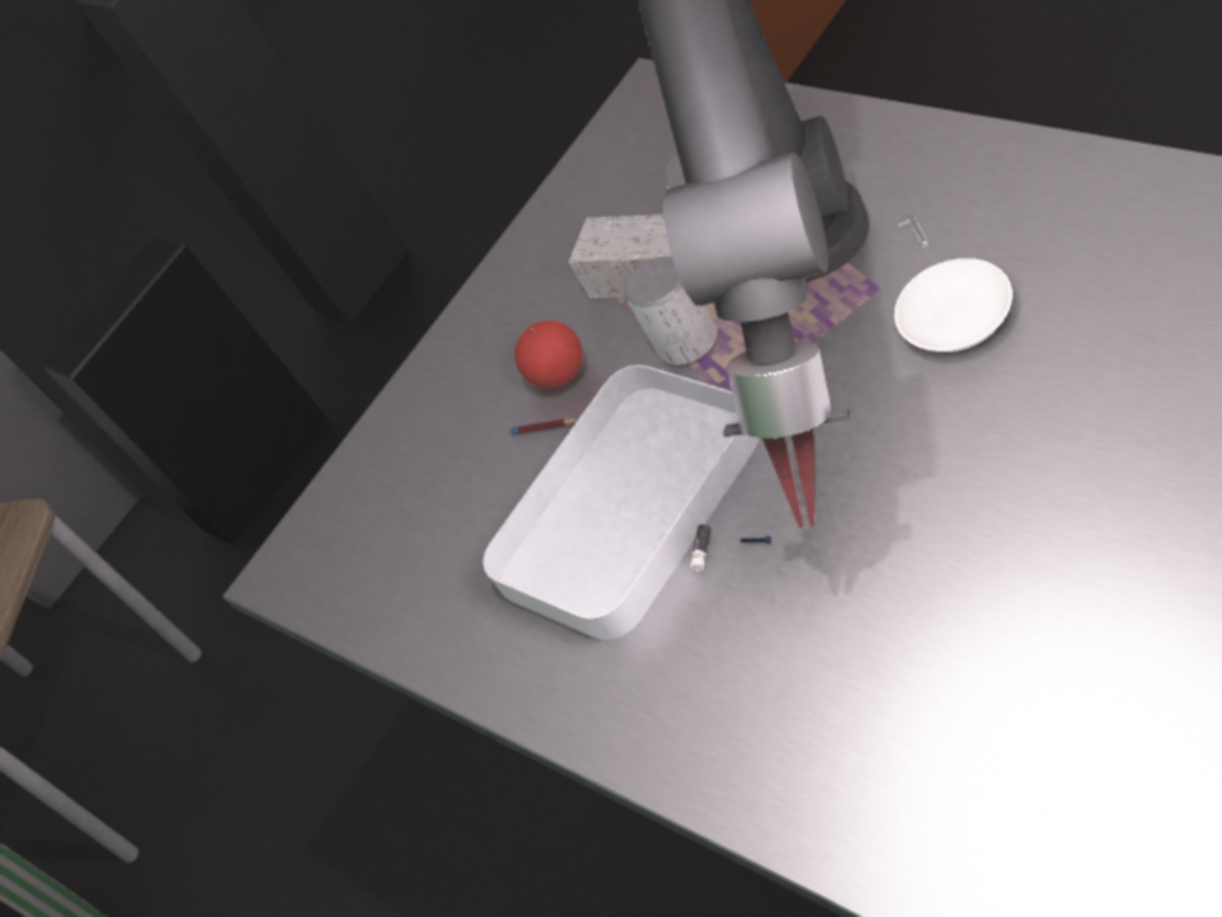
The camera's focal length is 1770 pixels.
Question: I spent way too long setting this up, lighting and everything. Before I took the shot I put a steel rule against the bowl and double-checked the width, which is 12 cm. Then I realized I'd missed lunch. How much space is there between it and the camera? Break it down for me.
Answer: Real span = 12.0 cm (given)
Edges: (897, 304), (1008, 304)
Apparent span = 1008 - 897 = 111 px
Distance = focal length × real span / apparent span = 1770 × 12.0 / 111 = 191.4 cm
